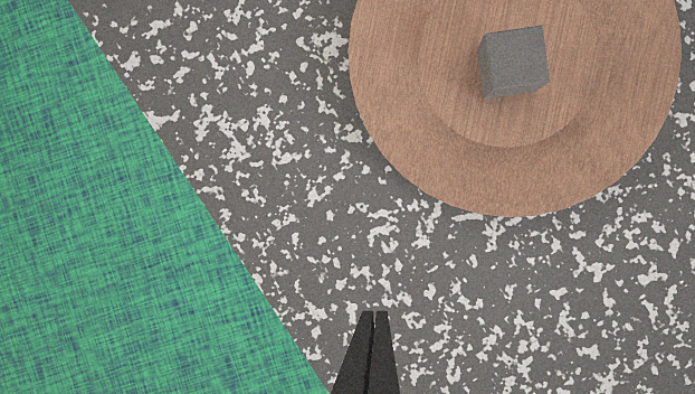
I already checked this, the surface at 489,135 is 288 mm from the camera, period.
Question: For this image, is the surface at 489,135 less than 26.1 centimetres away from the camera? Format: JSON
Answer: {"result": false}

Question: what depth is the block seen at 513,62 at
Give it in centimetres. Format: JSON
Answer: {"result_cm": 24.9}

